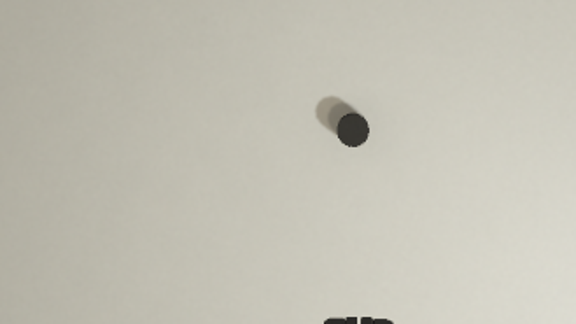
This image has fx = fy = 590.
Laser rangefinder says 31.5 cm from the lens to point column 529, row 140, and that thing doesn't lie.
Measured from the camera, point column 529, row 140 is 31.5 cm away.
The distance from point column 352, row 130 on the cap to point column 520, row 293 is 14 cm.
